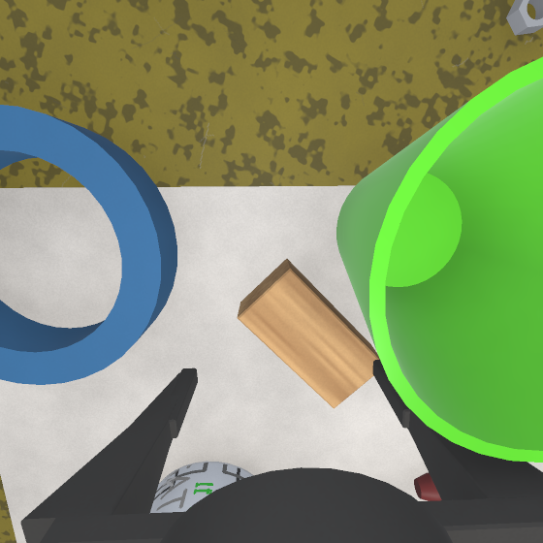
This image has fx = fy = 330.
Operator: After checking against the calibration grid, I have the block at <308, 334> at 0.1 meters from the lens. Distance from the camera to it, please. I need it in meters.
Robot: 0.1 meters
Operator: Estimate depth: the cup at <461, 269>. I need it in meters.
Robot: approximately 0.103 meters
